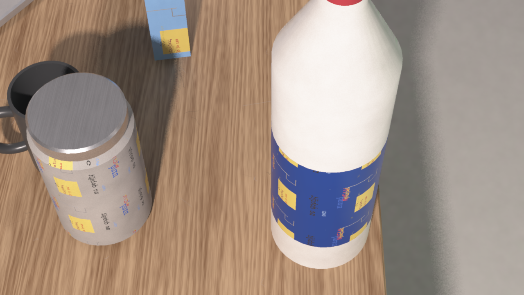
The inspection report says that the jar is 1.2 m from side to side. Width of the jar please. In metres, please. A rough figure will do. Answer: 1.2 m can't be right. It looks like about 0.08 m.
